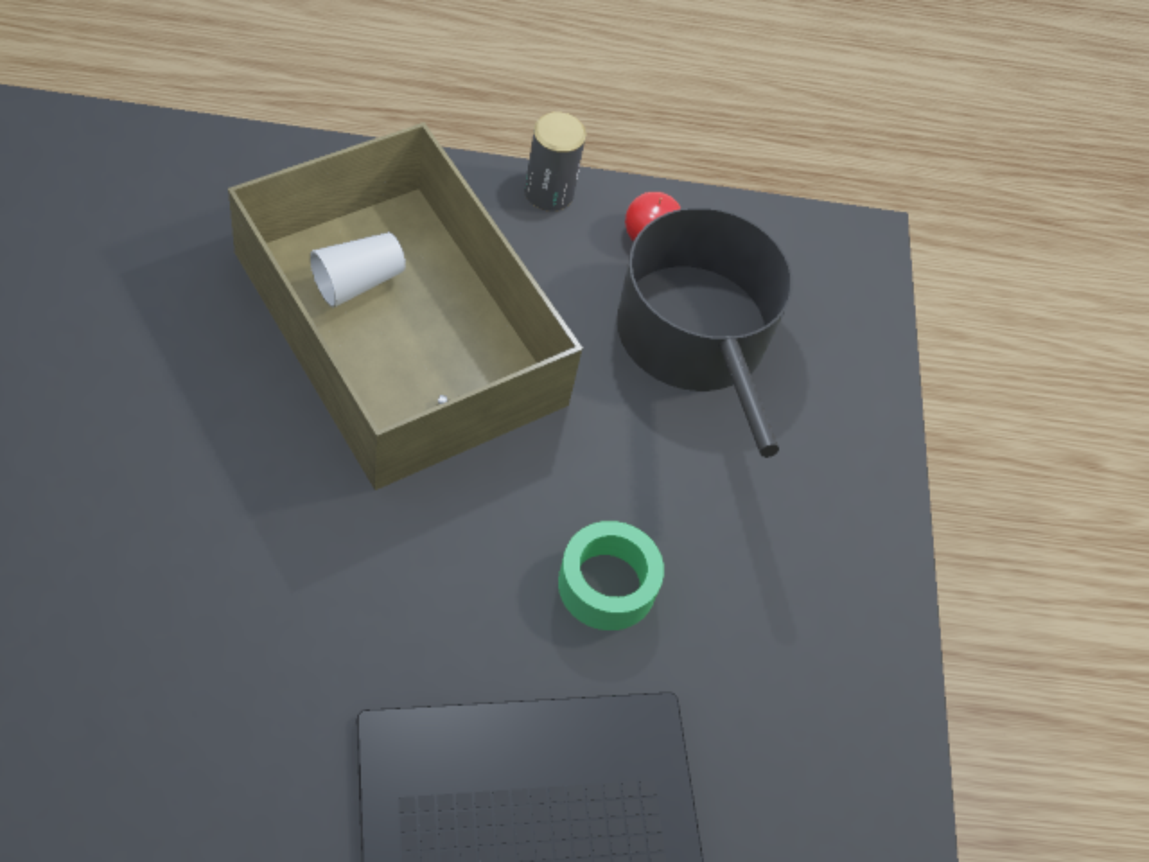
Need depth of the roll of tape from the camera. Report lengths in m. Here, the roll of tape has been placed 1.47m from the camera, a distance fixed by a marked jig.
1.47

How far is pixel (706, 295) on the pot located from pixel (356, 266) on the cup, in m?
0.41

